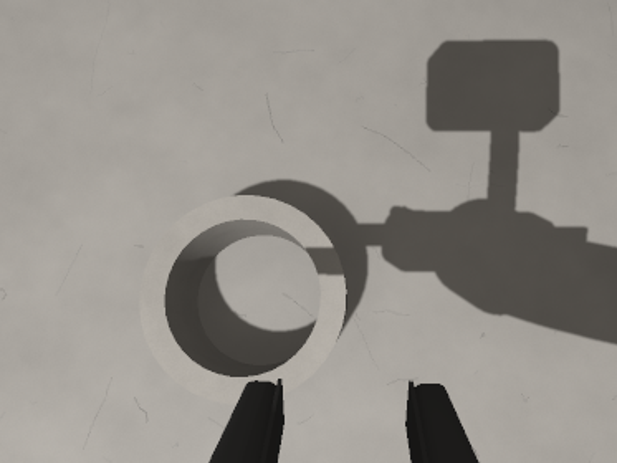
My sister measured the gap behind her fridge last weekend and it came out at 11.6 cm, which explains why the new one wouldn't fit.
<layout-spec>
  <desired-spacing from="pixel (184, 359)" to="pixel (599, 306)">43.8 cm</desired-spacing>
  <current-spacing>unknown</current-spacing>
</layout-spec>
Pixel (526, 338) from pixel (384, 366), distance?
8.3 cm
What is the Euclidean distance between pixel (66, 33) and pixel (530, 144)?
30.4 cm
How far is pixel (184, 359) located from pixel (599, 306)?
22.9 cm
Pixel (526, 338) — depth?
25.1 cm
